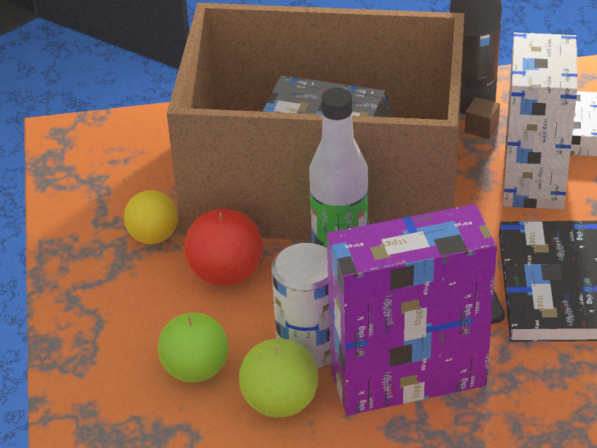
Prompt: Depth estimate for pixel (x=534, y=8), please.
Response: 3.09 m

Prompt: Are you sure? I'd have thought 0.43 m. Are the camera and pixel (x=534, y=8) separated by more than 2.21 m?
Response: yes

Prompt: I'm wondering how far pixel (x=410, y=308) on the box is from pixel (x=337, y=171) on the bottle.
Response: 0.19 m

